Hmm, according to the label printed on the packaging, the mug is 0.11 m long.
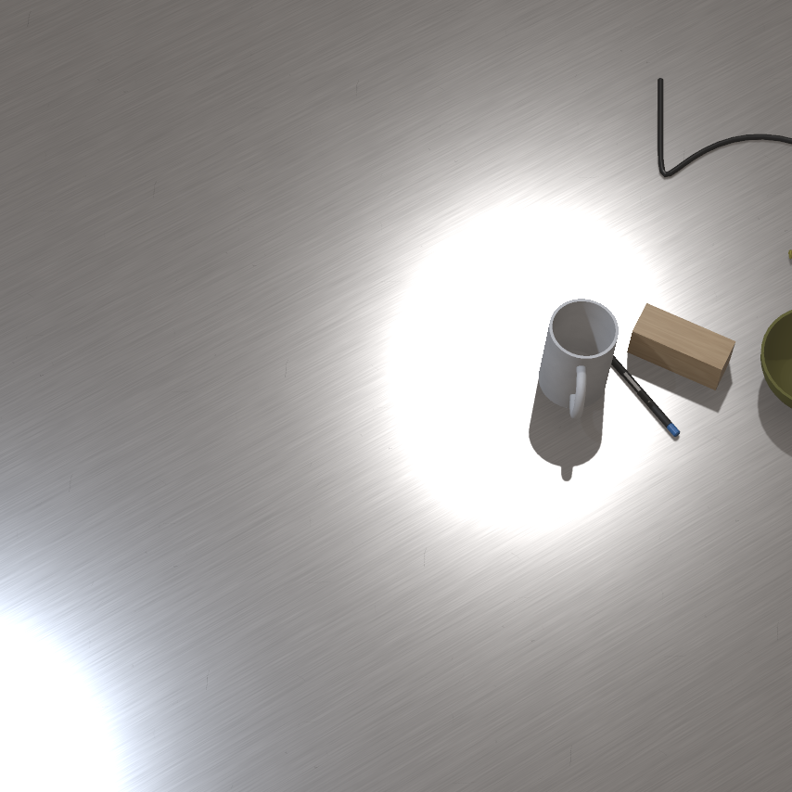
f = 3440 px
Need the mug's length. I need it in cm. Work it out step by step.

Actual span ≈ 11.0 cm (from the question)
No estimate is needed, so the answer is 11.0 cm.
